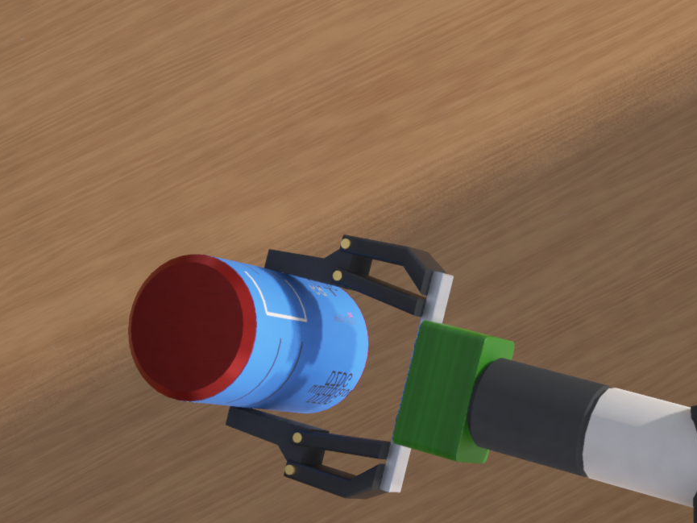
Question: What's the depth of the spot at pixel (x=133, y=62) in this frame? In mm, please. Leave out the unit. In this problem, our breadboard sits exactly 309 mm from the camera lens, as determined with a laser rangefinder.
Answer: 2119

